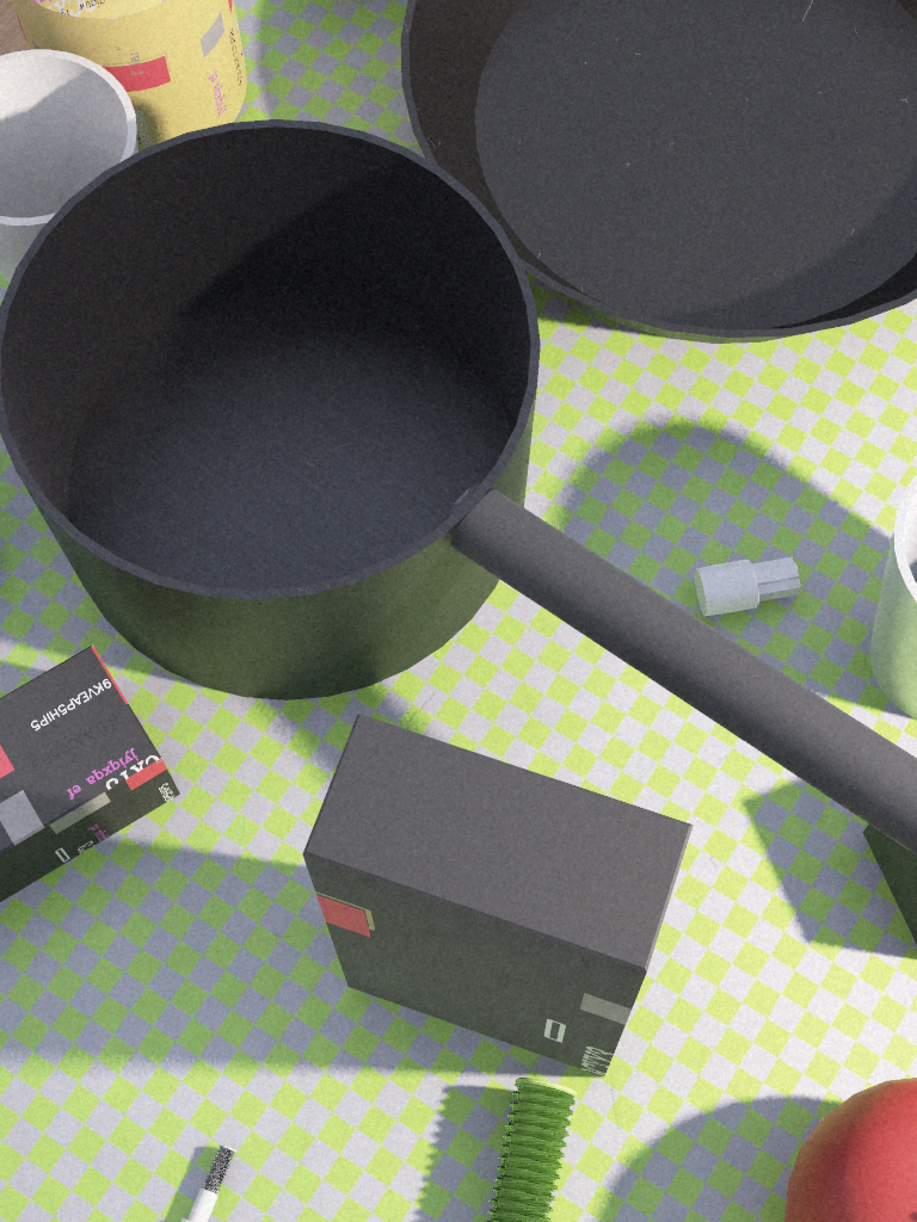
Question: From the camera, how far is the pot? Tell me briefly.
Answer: 67.2 cm from the camera.

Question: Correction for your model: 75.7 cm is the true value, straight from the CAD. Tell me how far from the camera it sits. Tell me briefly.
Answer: The depth is 75.7 cm.

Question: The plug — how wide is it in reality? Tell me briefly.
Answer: 1.9 cm wide.

